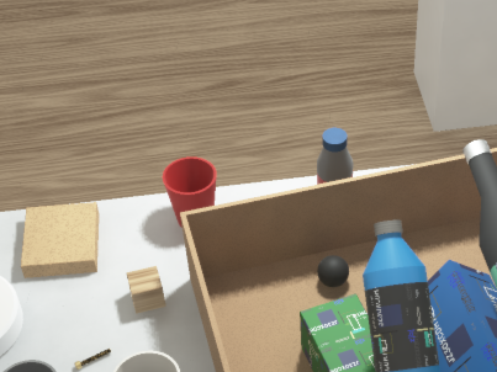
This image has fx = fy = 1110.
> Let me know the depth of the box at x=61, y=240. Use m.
1.39 m
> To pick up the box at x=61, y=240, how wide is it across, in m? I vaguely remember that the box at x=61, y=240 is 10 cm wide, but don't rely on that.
0.09 m
